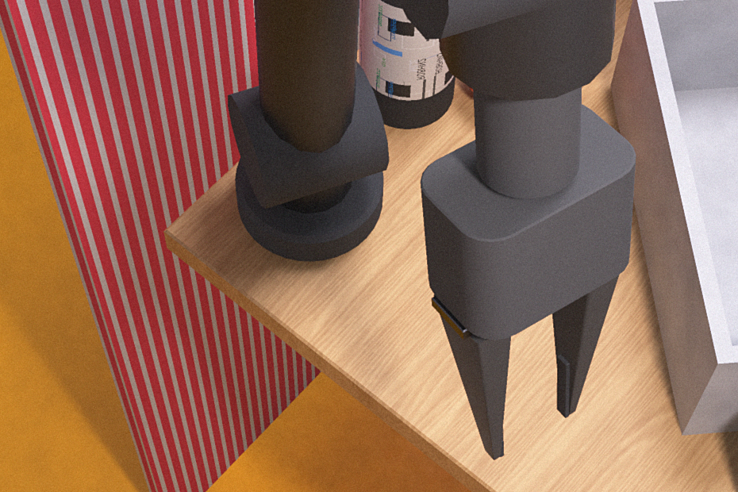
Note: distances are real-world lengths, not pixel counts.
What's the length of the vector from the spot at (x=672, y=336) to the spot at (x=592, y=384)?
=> approx. 2.6 inches
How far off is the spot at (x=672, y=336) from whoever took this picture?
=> approx. 42.6 inches
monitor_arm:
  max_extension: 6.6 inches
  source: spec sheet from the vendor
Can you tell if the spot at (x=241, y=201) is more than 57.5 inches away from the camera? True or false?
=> false
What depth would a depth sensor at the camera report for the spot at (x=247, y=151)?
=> approx. 42.3 inches
